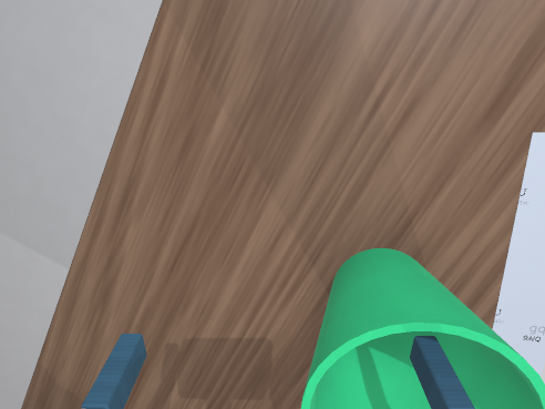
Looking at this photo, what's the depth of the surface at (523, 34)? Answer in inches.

6 inches.

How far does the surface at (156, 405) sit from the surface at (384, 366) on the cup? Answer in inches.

6.7 inches.

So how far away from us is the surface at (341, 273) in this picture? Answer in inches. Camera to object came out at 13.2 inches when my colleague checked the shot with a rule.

13.2 inches.

